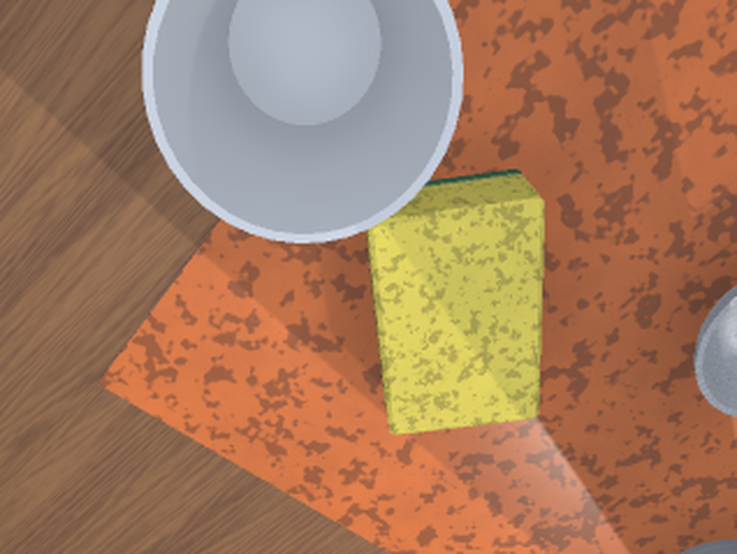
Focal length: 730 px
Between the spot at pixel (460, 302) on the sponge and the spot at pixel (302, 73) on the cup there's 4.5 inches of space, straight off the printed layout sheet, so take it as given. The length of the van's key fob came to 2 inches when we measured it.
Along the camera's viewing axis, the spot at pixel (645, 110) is 13 inches out.
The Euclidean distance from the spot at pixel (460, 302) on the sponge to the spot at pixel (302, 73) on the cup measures 4.5 inches.
